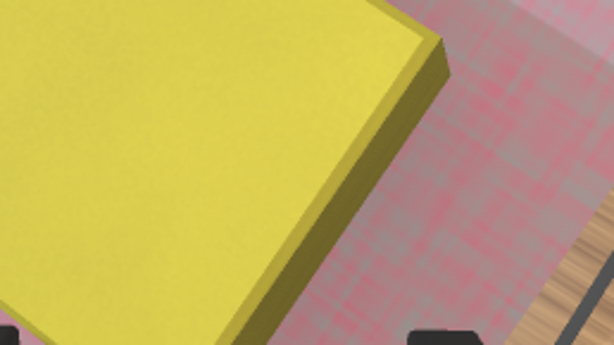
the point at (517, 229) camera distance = 5.5 inches
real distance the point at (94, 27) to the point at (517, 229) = 2.5 inches
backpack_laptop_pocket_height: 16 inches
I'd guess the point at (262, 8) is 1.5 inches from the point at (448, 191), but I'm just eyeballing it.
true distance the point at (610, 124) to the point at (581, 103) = 0.2 inches
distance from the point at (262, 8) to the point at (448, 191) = 1.6 inches
